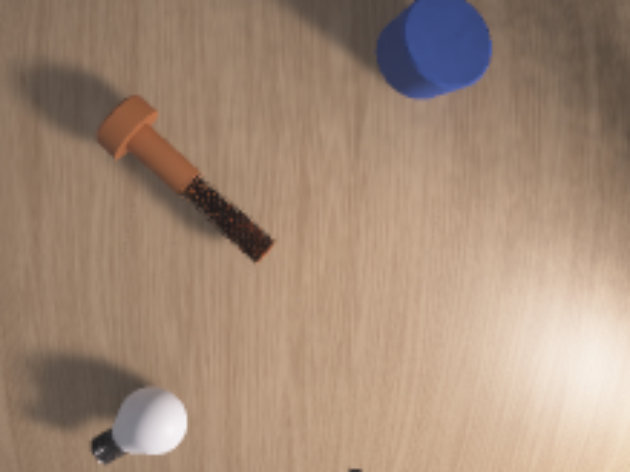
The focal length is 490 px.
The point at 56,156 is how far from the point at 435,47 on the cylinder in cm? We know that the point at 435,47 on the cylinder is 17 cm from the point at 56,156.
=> 17 cm
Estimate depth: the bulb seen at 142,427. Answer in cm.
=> 18.9 cm
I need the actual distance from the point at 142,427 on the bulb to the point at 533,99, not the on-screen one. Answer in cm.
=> 24.5 cm
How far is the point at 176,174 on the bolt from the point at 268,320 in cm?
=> 8.1 cm
